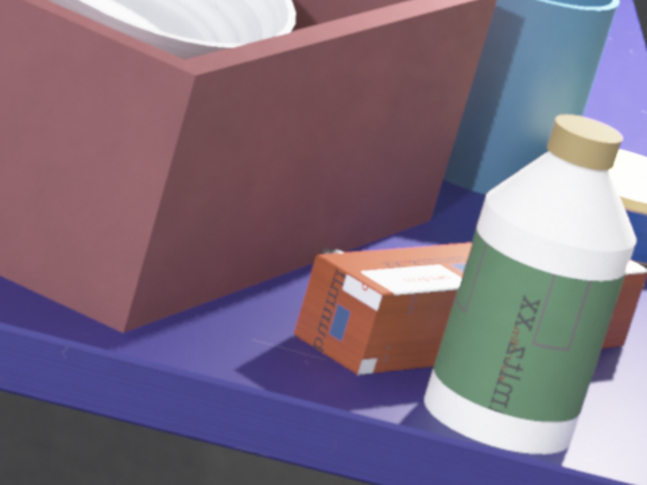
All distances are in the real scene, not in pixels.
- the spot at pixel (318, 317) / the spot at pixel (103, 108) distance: 14 centimeters
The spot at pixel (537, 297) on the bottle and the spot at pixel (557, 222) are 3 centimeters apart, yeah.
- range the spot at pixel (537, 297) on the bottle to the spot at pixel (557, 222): 3 centimeters
